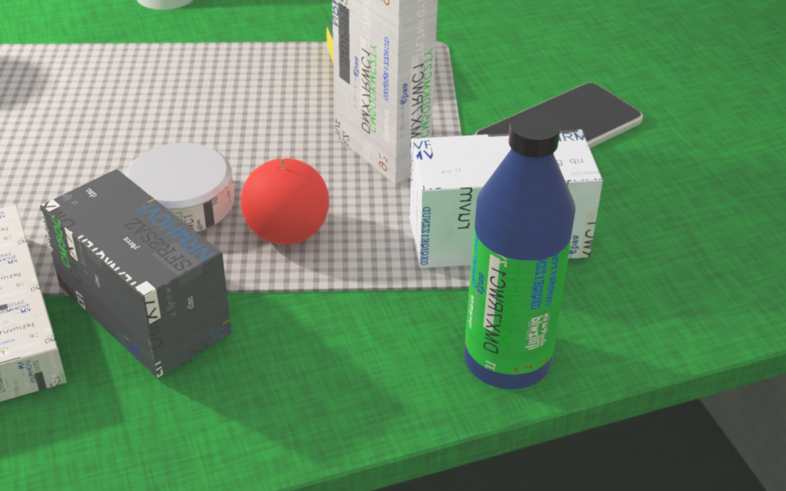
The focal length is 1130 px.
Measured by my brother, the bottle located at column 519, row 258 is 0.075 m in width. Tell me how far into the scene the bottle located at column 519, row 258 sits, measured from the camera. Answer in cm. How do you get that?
Actual size = 7.5 cm (from the question)
Edges: (473, 245), (568, 254)
Apparent size = √((568 - 473)² + (254 - 245)²) = 95 px
Depth = focal length · actual size / apparent size = 1130 · 7.5 / 95 = 89.2 cm
